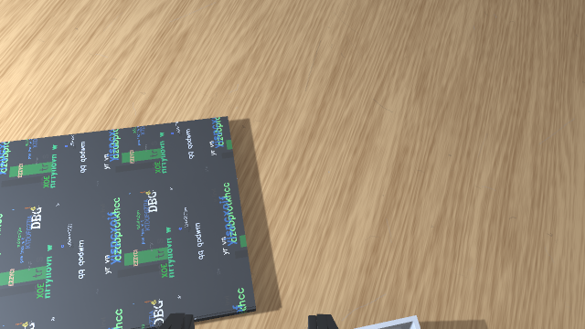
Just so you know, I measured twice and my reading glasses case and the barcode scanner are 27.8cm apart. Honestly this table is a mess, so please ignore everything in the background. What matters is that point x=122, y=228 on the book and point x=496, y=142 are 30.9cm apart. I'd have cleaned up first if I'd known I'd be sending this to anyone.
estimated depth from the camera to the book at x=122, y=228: 31.7cm
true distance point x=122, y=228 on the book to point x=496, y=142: 30.9cm
